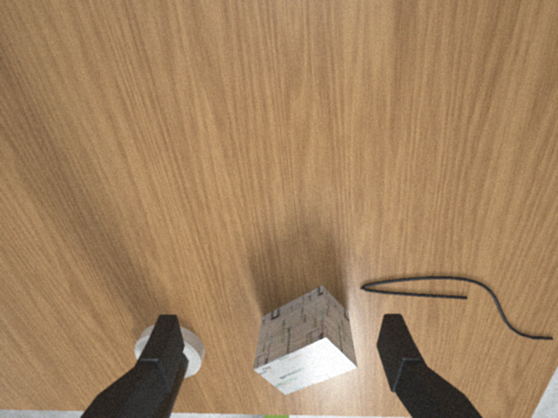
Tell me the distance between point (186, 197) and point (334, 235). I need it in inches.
6

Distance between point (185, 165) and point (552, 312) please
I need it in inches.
16.6

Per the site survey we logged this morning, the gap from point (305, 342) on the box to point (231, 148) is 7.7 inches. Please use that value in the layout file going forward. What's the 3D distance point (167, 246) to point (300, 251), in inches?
5.7

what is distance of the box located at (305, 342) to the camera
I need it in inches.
11

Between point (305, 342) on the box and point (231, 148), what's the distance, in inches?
7.7

